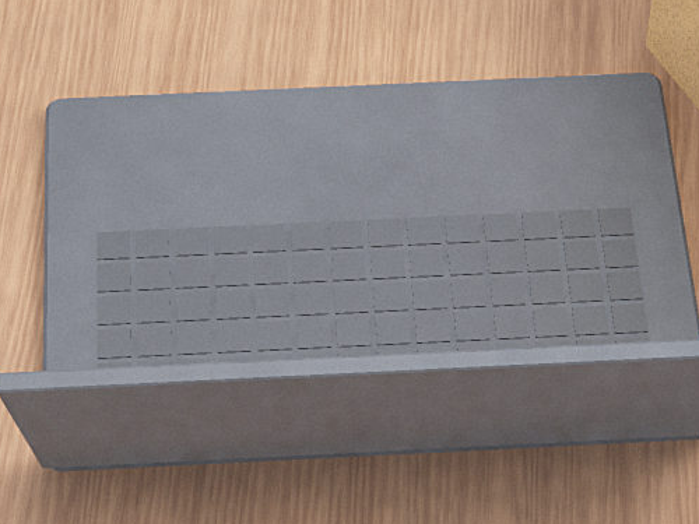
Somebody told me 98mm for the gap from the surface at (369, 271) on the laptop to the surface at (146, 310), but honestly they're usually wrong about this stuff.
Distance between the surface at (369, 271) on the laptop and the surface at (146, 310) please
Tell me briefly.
110mm
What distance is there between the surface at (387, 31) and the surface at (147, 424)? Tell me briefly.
About 338mm, straight-line.
